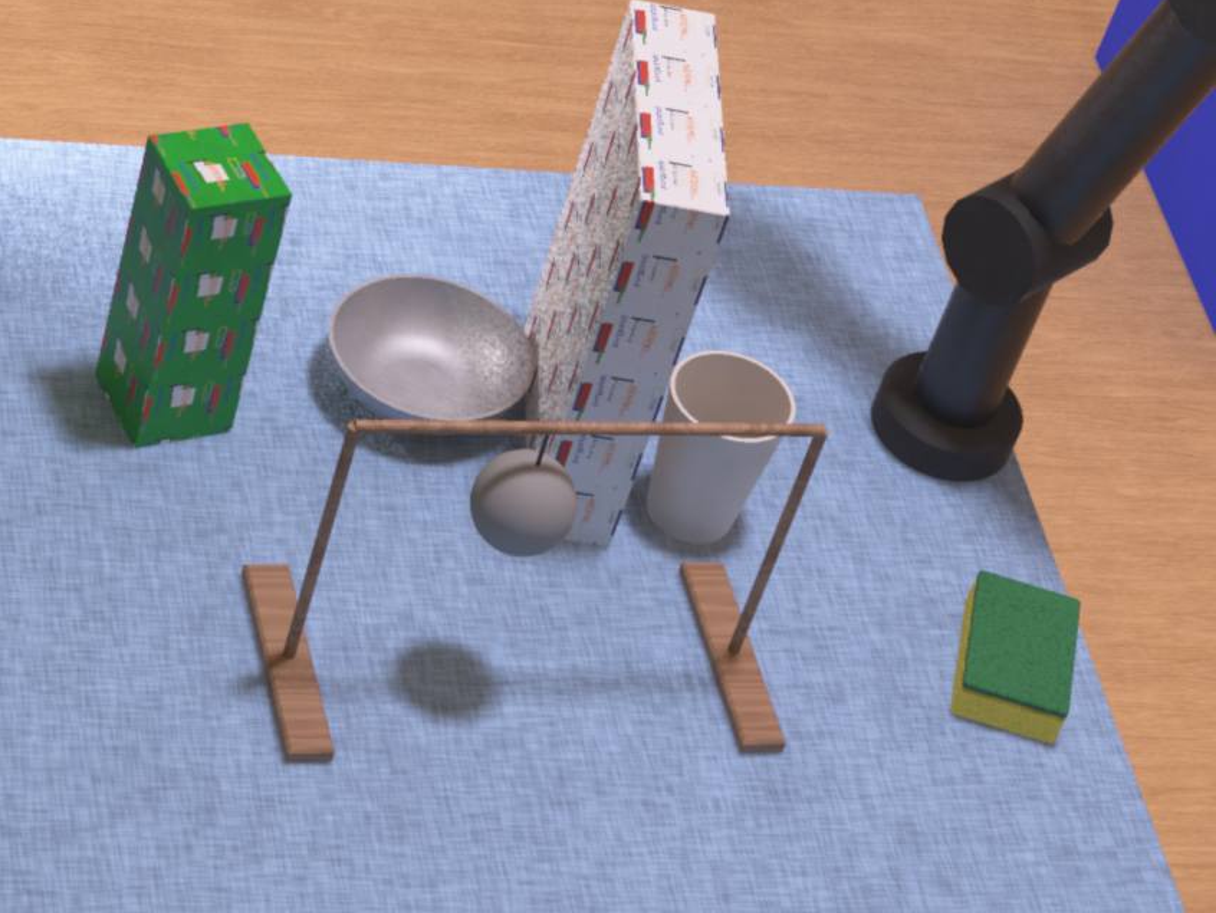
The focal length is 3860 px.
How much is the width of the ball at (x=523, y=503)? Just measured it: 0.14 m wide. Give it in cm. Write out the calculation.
Physical span = 14.0 cm, as given
Answer: 14.0 cm
